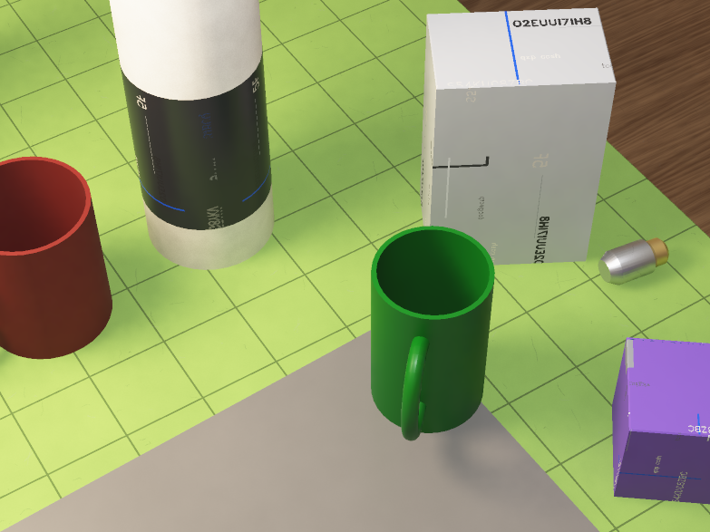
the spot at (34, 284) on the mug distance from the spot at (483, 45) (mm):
308
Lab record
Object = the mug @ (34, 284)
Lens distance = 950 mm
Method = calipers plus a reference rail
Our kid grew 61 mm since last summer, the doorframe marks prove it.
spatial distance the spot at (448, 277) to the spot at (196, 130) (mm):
189
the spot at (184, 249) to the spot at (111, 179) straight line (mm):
111
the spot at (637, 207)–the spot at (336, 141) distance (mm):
236
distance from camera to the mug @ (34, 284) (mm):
950
